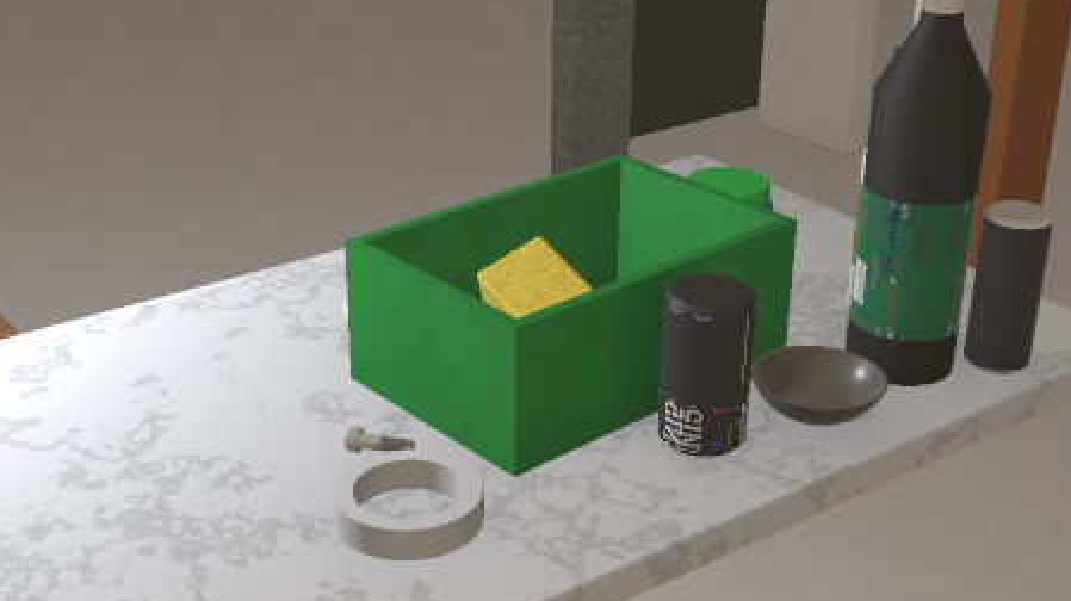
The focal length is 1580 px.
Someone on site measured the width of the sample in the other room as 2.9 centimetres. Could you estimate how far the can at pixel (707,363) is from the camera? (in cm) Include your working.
True size ≈ 6.3 cm
Edge pixels: (661, 363), (749, 368)
Size in pixels = √((749 - 661)² + (368 - 363)²) = 88 px
Distance = focal length · true size / size in pixels = 1580 · 6.3 / 88 = 113.1 cm
